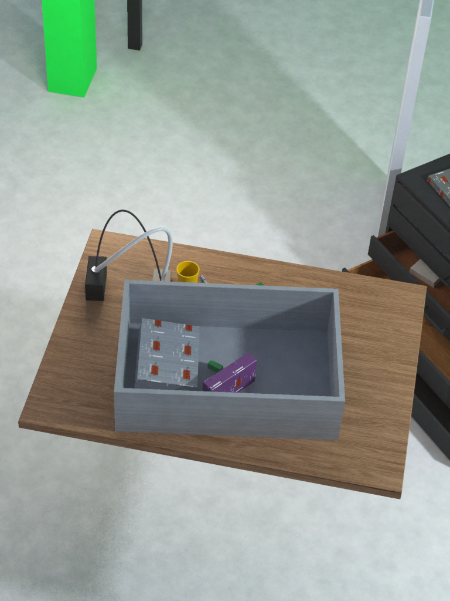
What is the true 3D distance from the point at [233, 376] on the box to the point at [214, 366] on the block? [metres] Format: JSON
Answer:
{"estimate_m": 0.12}
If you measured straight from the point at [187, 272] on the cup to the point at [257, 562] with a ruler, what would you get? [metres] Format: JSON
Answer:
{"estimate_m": 0.96}
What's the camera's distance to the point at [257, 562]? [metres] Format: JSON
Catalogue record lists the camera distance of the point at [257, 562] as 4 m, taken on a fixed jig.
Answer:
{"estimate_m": 4}
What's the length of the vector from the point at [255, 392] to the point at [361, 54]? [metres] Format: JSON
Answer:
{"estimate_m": 2.7}
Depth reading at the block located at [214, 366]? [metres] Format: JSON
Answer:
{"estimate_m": 3.56}
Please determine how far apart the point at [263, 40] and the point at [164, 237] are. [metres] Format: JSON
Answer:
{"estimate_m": 1.36}
